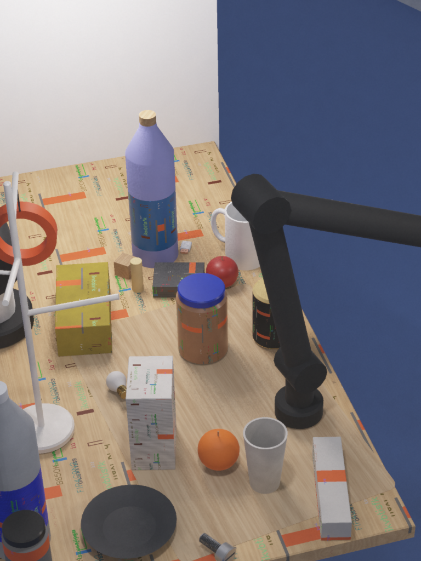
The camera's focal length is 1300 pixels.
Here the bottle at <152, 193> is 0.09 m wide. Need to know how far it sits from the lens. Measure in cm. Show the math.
Physical span ~ 9.0 cm (your figure)
Edges: (127, 190), (175, 187)
Span in pixels = sqrt((175 - 127)**2 + (190 - 187)**2) = 48 px
Distance from the camera = focal length * physical span / span in pixels = 1300 * 9.0 / 48 = 243.8 cm
